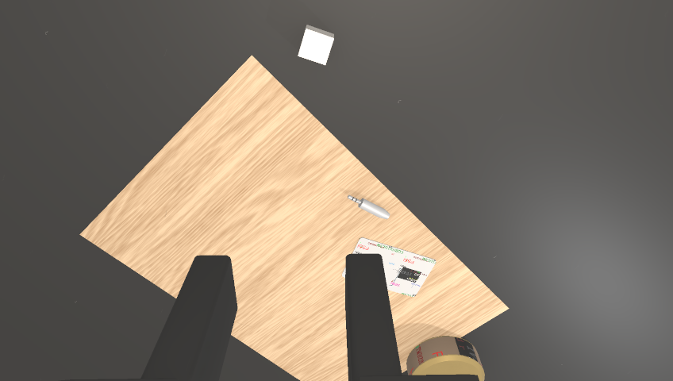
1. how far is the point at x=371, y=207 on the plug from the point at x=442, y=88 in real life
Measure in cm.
about 12 centimetres
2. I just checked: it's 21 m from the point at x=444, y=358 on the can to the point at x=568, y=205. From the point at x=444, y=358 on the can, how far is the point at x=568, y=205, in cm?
About 21 centimetres, going by the photo. Is 21 m a typo?
